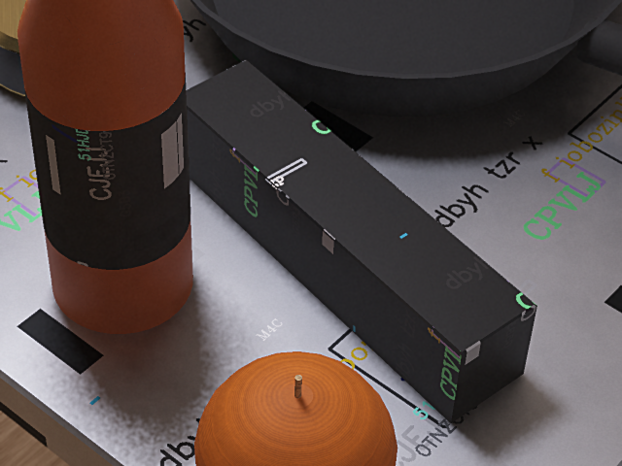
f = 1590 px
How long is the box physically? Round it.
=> 7 inches
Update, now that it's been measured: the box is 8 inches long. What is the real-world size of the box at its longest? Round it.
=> 8 inches
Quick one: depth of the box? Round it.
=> 27 inches
